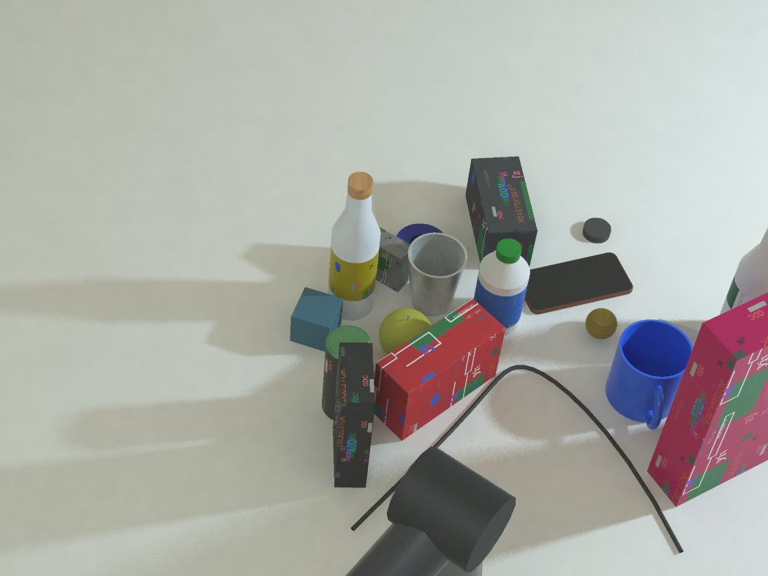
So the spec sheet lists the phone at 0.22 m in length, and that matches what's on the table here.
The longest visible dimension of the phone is 0.22 m.
